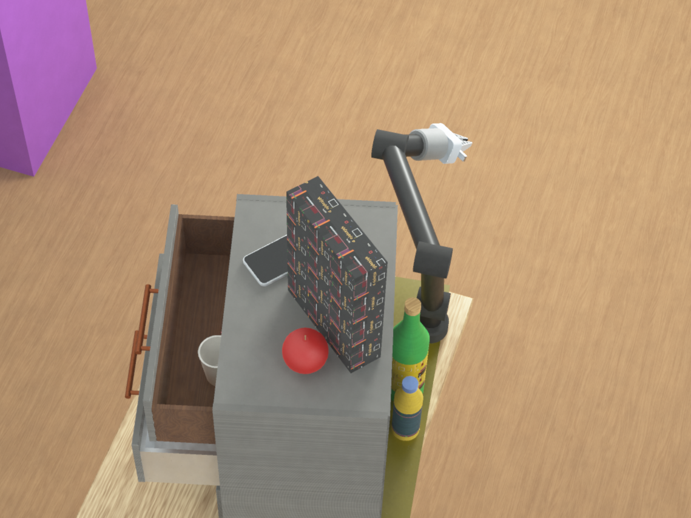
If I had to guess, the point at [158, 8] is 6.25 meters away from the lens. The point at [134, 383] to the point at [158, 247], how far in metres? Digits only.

0.44

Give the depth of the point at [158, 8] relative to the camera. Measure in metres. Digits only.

4.85

